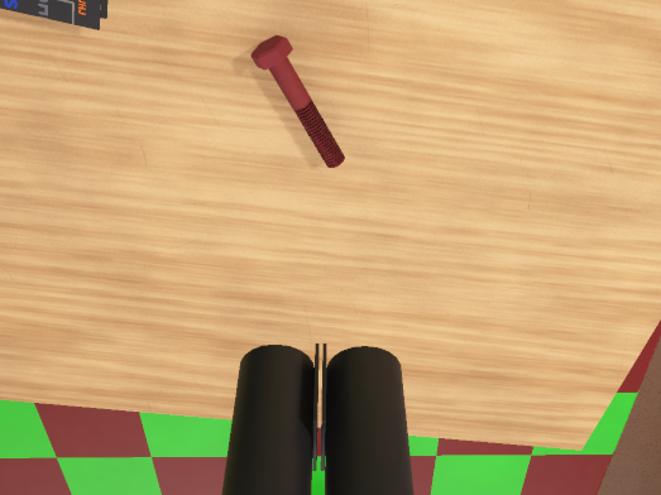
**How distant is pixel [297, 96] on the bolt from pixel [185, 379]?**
Close to 6.9 inches.

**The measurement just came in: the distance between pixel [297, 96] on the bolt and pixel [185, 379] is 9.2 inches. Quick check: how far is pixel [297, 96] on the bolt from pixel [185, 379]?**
It comes to 9.2 inches.

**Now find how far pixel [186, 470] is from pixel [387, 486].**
I get 17.9 inches.

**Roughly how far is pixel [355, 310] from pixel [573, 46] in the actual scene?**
7.8 inches

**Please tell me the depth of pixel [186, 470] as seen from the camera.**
Depth: 21.6 inches.

